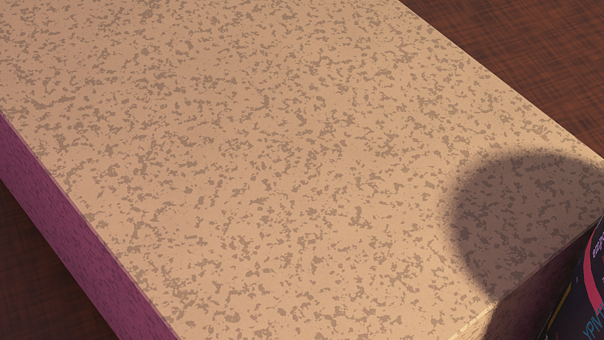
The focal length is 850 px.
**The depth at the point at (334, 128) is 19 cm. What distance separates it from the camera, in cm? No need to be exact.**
In camera coordinates, the point at (334, 128) has a depth of 19 cm.

